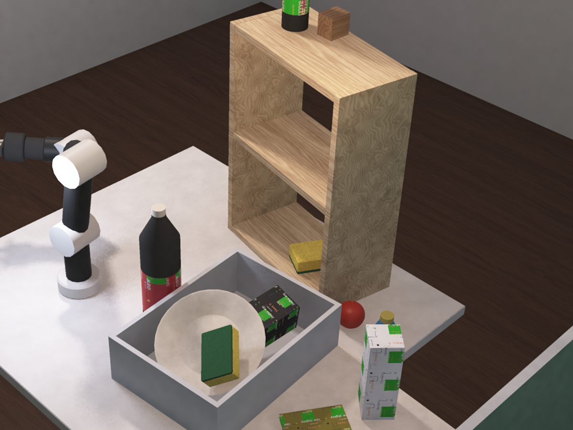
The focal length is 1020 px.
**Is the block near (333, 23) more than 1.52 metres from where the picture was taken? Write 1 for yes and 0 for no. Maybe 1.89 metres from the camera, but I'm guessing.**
1

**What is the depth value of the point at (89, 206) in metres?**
2.23

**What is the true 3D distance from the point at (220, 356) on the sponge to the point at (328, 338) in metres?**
0.28

